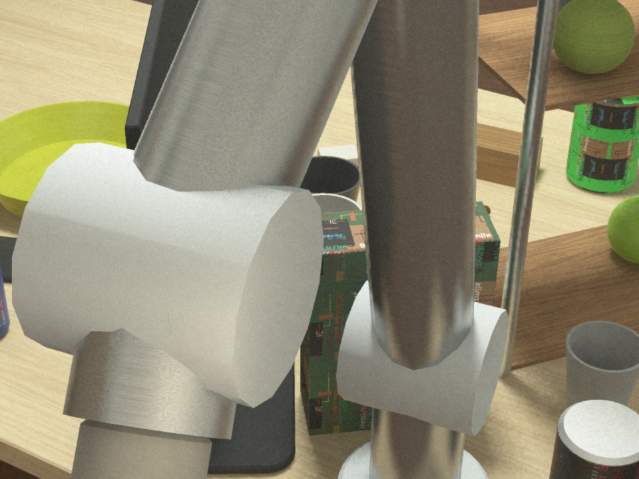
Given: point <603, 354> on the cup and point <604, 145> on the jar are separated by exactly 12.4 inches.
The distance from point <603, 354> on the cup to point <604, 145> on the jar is 12.4 inches.
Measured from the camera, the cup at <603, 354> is 38.6 inches away.
